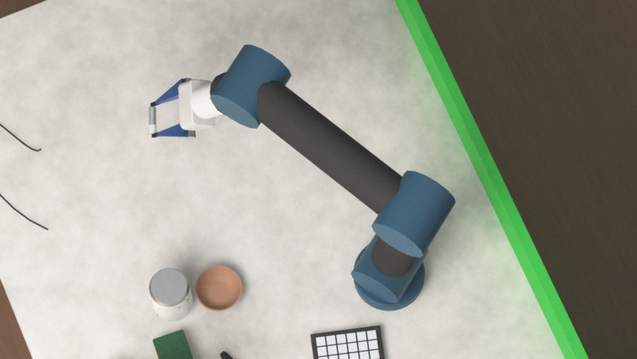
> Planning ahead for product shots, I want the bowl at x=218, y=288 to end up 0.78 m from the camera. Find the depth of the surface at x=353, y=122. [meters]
I'd say 4.67 m.
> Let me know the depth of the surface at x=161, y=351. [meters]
I'd say 4.49 m.
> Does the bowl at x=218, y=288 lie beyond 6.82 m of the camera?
no
